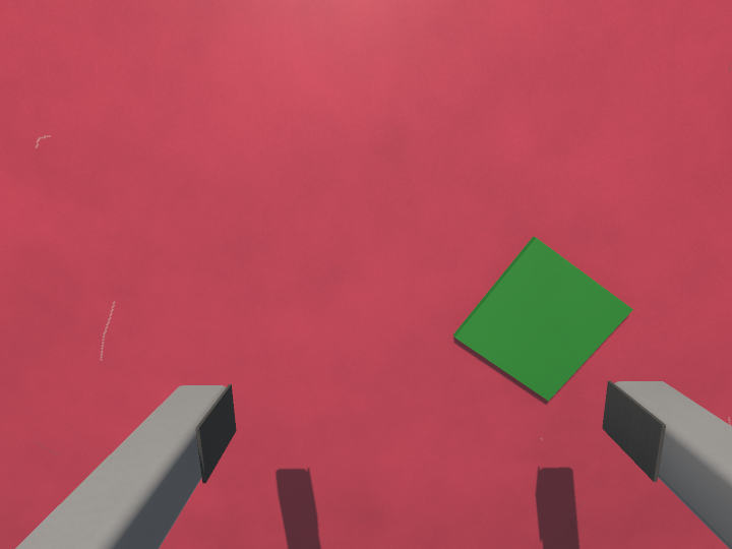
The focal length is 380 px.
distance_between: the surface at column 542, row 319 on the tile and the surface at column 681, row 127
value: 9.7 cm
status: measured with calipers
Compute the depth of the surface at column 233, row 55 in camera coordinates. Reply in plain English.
Measured from the camera, the surface at column 233, row 55 is 15.5 cm away.
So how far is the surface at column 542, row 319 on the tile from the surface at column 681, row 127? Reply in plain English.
The Euclidean distance from the surface at column 542, row 319 on the tile to the surface at column 681, row 127 measures 9.7 cm.
